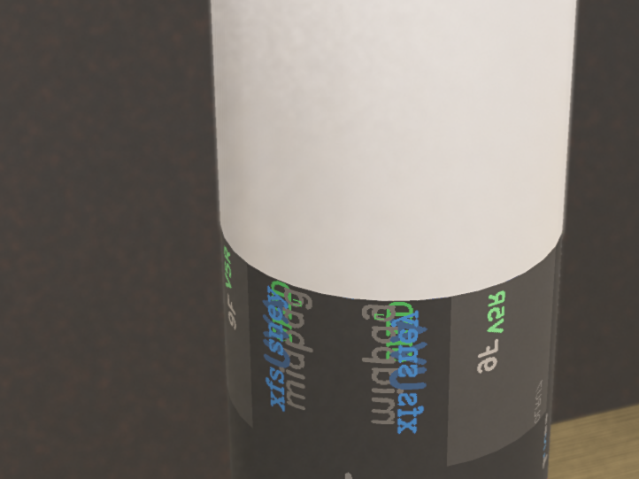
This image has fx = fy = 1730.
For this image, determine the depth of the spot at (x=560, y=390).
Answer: 1089 mm
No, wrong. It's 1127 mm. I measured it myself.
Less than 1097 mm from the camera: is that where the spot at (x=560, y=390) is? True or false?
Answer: False
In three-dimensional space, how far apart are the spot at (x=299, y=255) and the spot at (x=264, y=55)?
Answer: 51 mm
